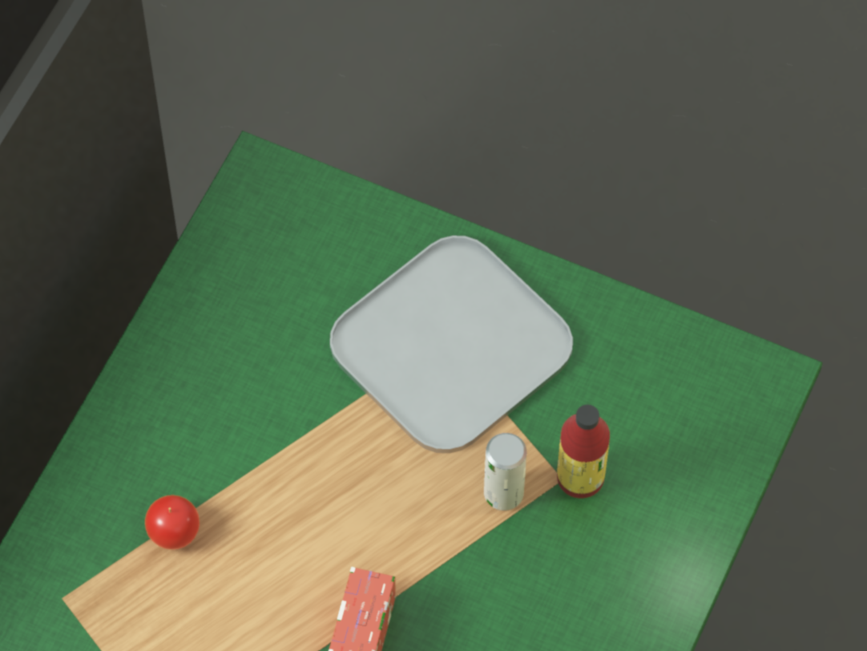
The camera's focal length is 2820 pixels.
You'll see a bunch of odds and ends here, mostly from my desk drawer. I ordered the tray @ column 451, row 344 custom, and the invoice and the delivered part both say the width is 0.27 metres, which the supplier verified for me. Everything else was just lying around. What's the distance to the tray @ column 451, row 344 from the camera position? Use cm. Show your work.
Physical size = 27.0 cm (from the question)
Edge pixels: (377, 403), (524, 283)
Size in pixels = sqrt((524 - 377)^2 + (403 - 283)^2) = 190 px
Depth = focal length * physical size / size in pixels = 2820 * 27.0 / 190 = 400.7 cm
